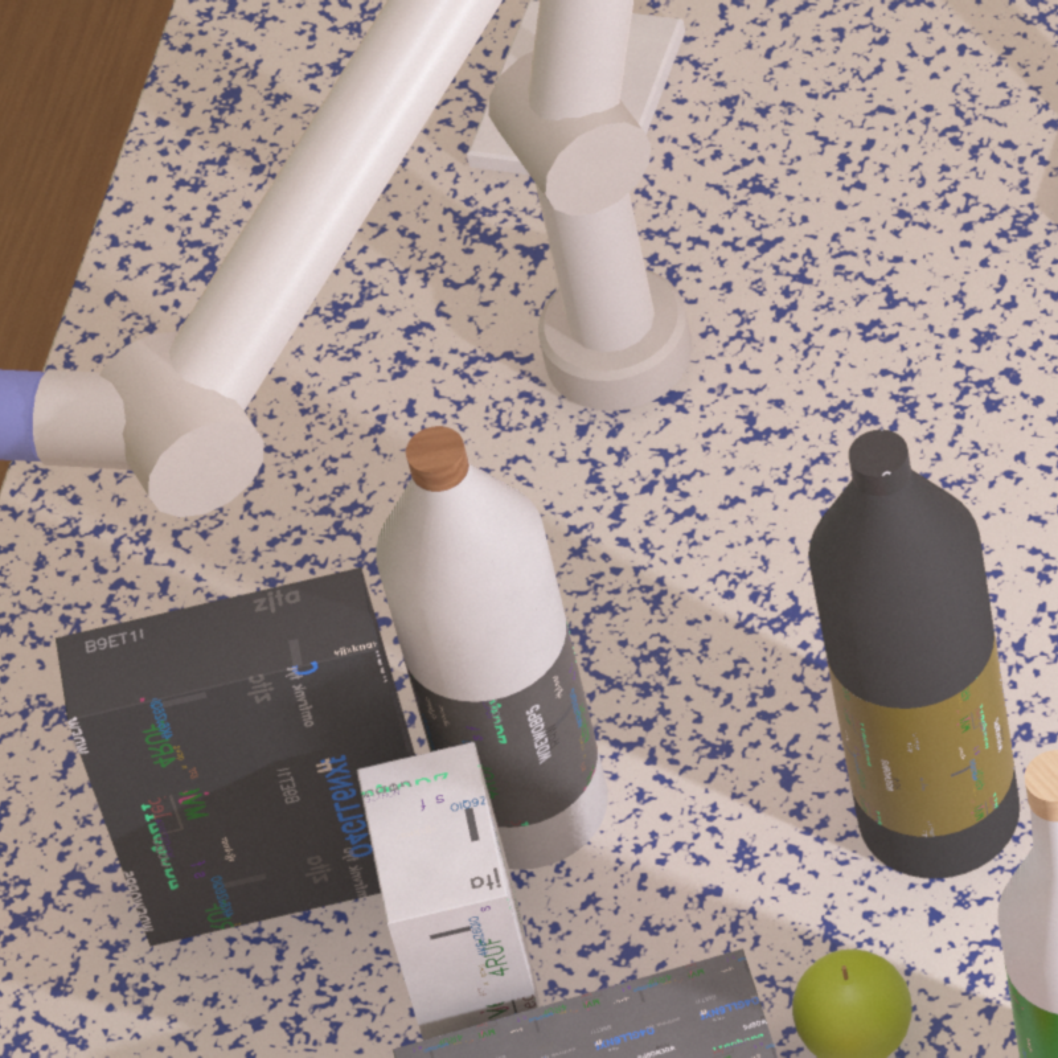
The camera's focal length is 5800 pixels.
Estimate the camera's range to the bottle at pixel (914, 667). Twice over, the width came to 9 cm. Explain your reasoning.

Physical span = 9.0 cm (as stated)
Endpoints: (829, 667), (994, 640)
Apparent span = sqrt((994 - 829)**2 + (667 - 640)**2) = 167 px
Distance = focal length * physical span / apparent span = 5800 * 9.0 / 167 = 312.6 cm
